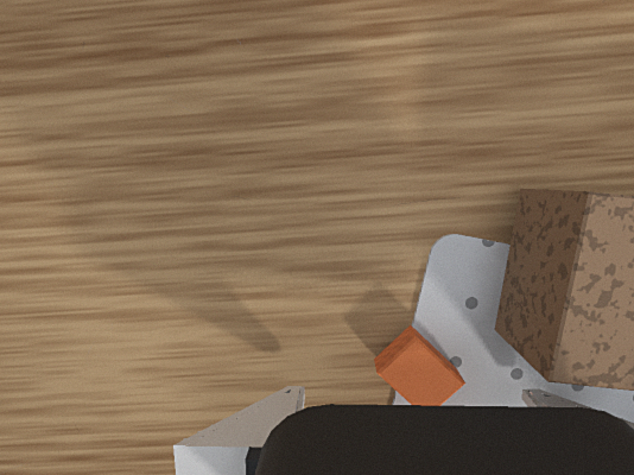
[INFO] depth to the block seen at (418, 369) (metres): 0.15
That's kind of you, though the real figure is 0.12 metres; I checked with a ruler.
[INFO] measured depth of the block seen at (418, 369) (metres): 0.12
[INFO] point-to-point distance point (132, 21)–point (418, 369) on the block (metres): 0.14
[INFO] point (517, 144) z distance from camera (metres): 0.12
